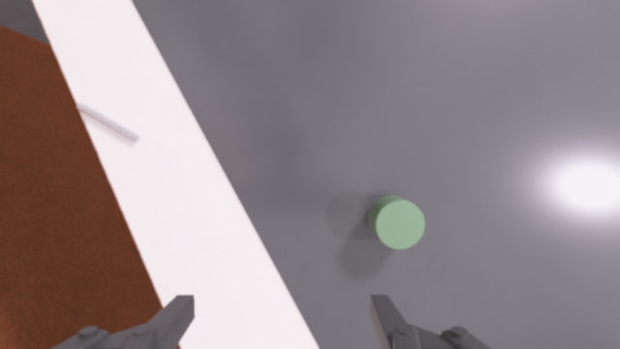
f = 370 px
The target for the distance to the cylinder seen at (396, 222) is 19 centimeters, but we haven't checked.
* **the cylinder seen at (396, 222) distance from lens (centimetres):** 23
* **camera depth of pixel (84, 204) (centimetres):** 79
